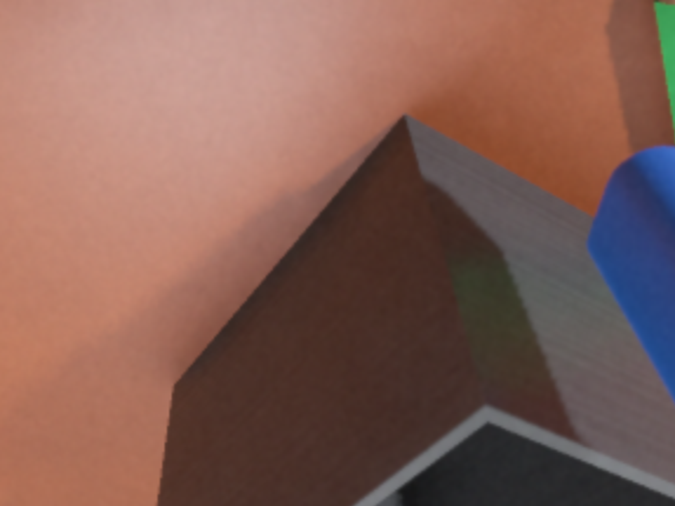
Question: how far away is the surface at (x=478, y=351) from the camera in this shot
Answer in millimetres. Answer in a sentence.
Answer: It's 109 millimetres away.

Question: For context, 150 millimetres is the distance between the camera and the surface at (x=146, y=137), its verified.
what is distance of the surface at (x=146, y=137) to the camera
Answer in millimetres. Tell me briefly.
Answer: 150 millimetres from the camera.

